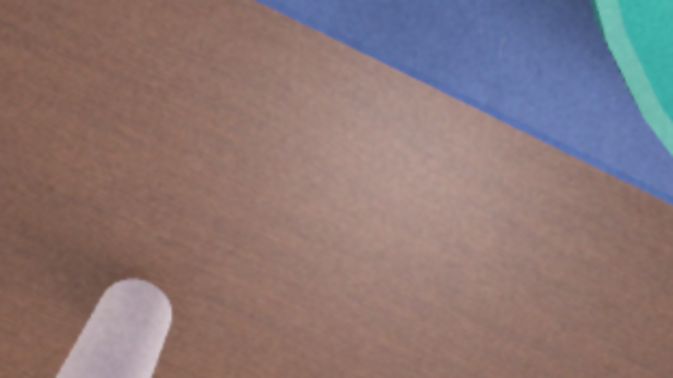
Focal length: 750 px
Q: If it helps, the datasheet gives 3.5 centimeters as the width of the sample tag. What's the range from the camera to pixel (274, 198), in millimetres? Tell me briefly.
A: 882 millimeters from the camera.
